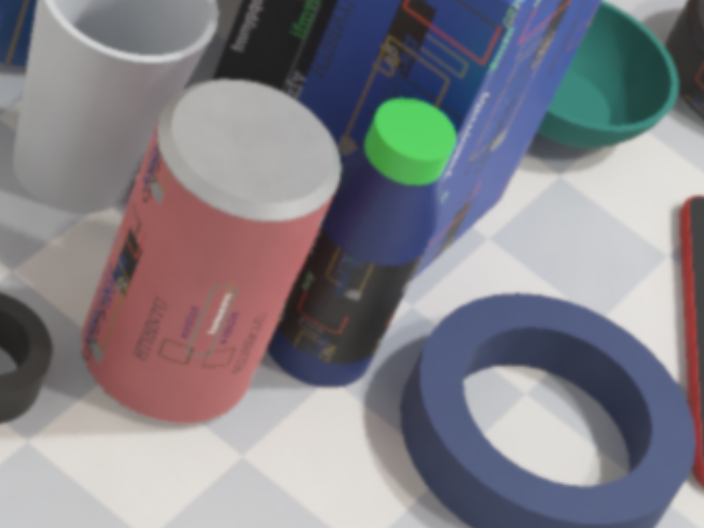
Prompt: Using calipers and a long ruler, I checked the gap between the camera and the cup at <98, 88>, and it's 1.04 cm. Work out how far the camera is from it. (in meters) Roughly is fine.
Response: I think there's been a mix-up: it looks like 1.04 m, not 1.04 cm.

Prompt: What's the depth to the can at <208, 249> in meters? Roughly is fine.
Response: About 0.97 m.

